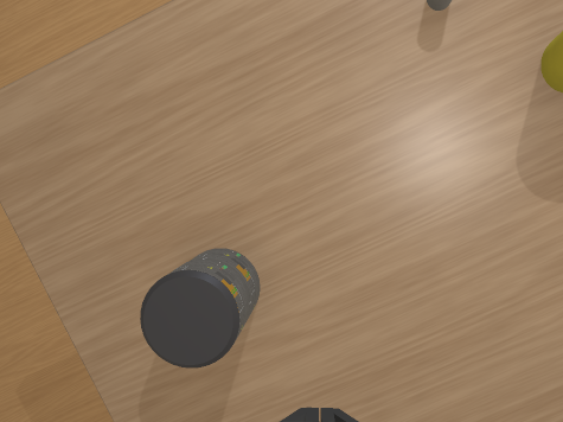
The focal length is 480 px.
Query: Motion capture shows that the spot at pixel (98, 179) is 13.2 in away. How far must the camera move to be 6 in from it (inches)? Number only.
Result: 7.2
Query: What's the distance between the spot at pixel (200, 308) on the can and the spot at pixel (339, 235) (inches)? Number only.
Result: 4.4
